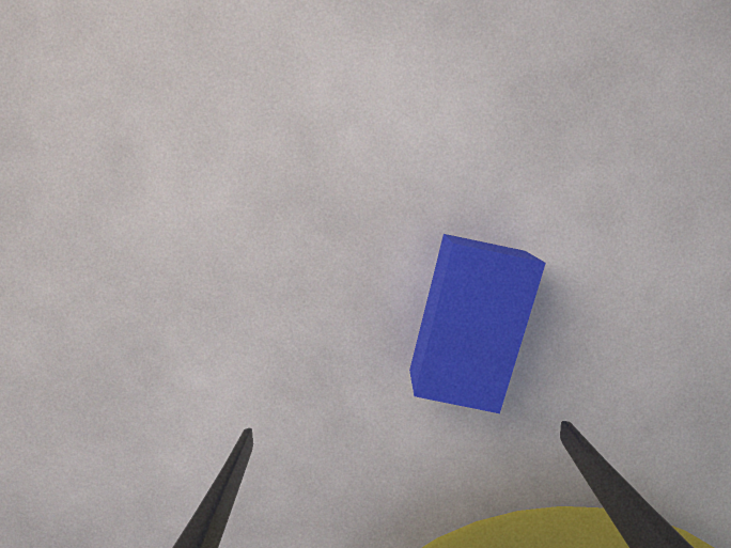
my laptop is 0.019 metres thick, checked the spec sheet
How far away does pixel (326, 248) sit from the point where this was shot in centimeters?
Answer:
19.1
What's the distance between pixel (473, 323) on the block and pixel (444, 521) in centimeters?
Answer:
11
